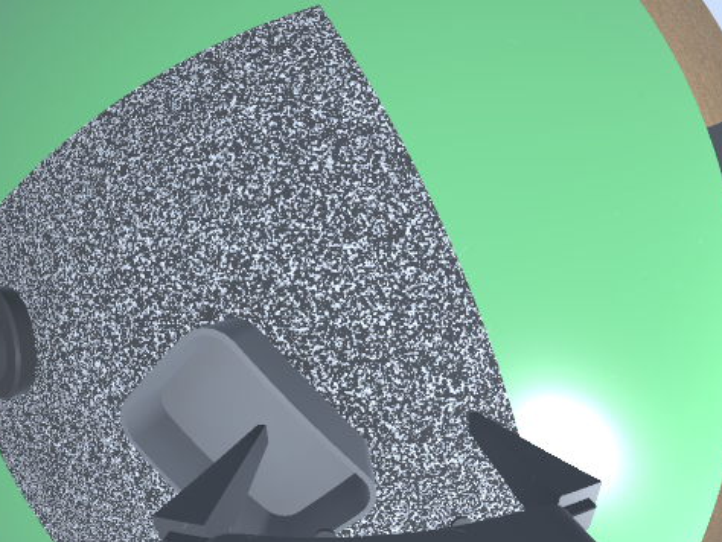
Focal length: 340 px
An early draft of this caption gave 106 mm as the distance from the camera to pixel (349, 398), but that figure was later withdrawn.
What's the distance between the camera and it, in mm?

174 mm

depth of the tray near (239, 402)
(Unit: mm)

167 mm

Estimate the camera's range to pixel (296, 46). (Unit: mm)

180 mm

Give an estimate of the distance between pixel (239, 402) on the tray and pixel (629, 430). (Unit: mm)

283 mm

